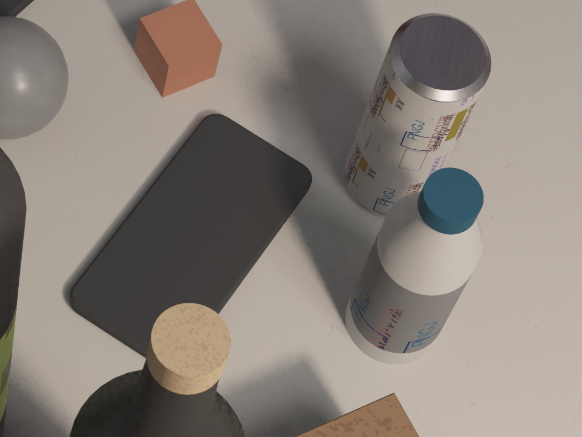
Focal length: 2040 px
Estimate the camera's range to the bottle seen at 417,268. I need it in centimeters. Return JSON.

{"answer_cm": 101.2}

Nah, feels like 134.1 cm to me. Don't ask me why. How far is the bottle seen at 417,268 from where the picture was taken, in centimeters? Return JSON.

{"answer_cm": 101.2}

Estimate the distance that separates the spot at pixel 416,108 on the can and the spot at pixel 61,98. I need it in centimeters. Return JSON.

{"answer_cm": 19.7}

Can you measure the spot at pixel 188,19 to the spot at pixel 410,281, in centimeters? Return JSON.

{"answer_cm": 22.2}

